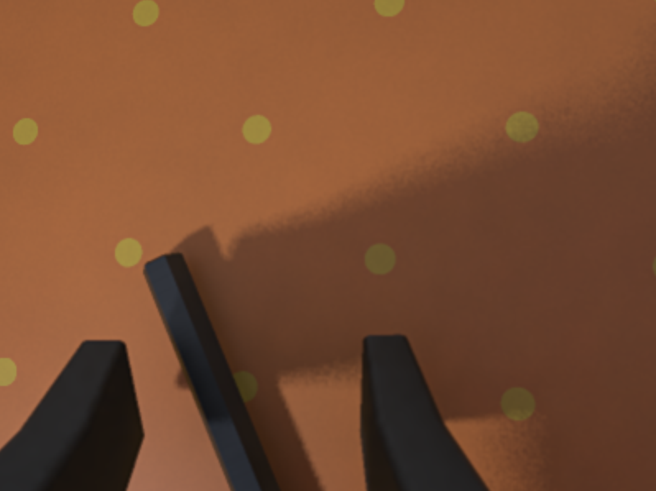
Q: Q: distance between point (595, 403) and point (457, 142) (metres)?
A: Looks like 0.048 meters.
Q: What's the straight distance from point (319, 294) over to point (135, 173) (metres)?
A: About 0.042 meters, straight-line.
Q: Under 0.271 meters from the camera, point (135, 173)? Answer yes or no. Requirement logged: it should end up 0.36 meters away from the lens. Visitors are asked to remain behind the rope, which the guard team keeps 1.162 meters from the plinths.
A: Yes
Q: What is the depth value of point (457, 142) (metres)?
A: Roughly 0.106 meters from the viewpoint.
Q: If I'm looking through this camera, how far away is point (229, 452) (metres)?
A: Roughly 0.097 meters.
